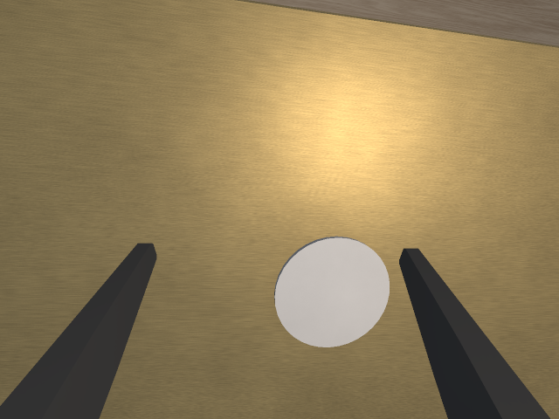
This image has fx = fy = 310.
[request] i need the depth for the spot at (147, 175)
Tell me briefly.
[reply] About 8.2 inches from the camera.
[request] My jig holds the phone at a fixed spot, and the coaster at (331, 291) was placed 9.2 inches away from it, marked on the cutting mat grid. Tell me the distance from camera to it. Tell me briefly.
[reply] No need to estimate: it's 9.2 inches.
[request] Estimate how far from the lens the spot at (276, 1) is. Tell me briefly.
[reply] The camera is 35.6 inches from the spot at (276, 1).
